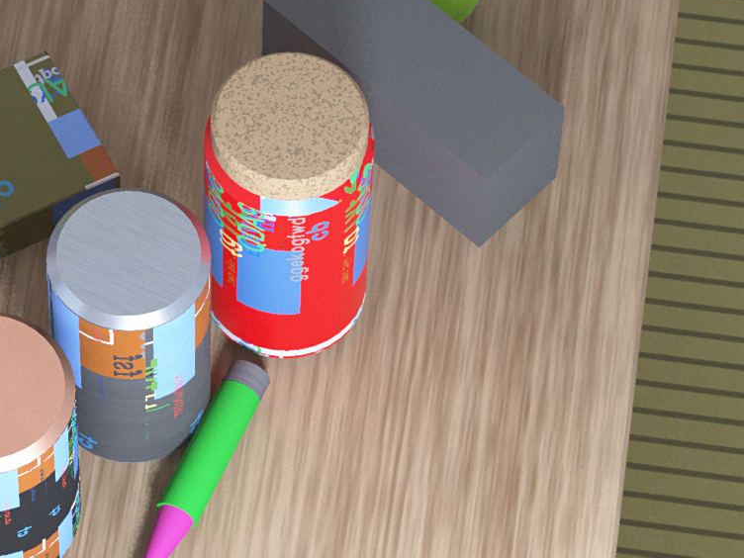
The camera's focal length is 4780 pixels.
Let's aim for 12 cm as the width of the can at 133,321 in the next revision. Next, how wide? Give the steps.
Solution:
Distance from the camera: about 192.9 cm
Edges: (49, 325), (210, 325)
Apparent size = 210 - 49 = 161 px
Actual size = distance from the camera * apparent size / focal length = 192.9 * 161 / 4780 = 6.5 cm
